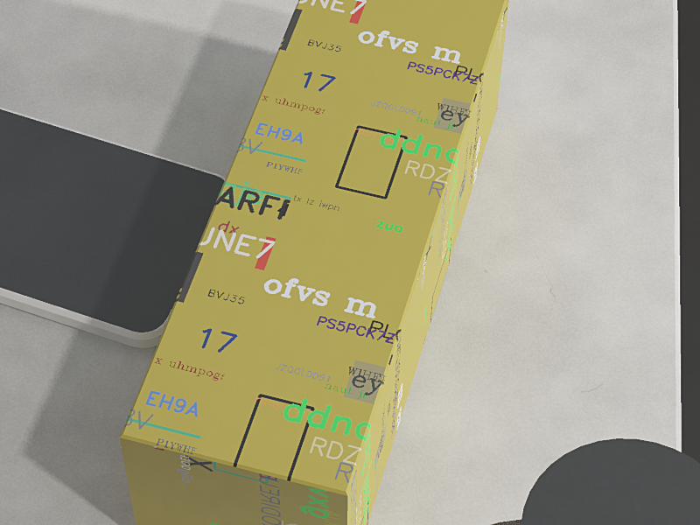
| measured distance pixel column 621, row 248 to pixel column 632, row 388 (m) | 0.057 |
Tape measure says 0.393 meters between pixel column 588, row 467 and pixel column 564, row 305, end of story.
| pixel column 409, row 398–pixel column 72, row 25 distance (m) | 0.208 |
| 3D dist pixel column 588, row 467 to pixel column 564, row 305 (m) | 0.393 |
